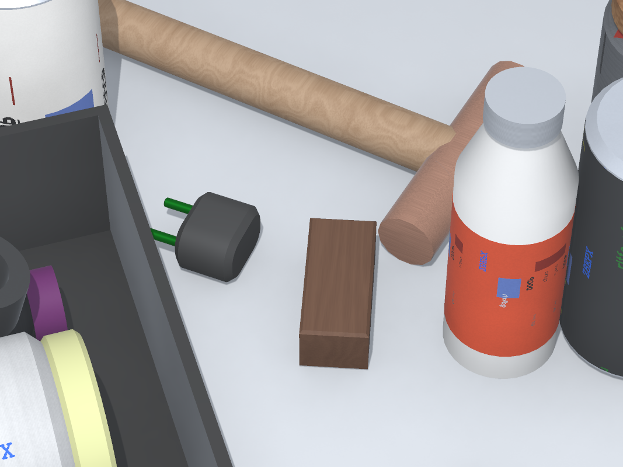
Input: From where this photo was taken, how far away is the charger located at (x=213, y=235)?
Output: ~892 mm
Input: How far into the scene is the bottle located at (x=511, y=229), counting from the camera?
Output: ~802 mm
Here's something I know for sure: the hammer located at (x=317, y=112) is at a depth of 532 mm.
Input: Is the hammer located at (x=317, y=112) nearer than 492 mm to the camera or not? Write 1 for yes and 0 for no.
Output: 0
